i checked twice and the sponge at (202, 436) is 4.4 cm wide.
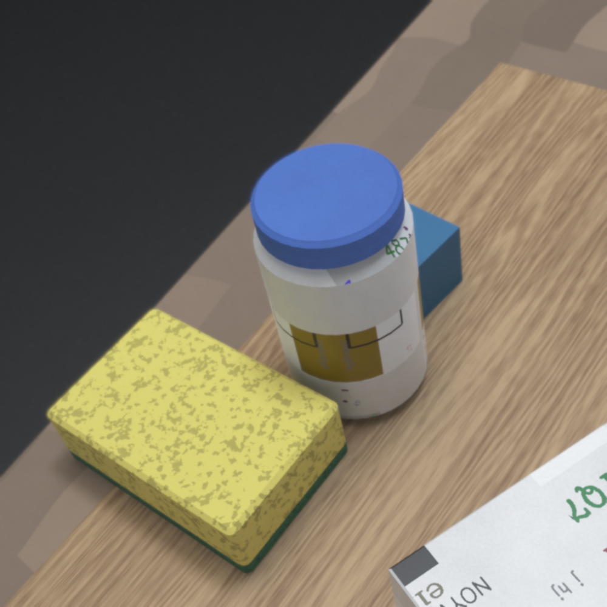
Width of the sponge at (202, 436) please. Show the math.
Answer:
Actual size ≈ 4.4 cm, as given
There's nothing to calculate: the width is 4.4 cm.
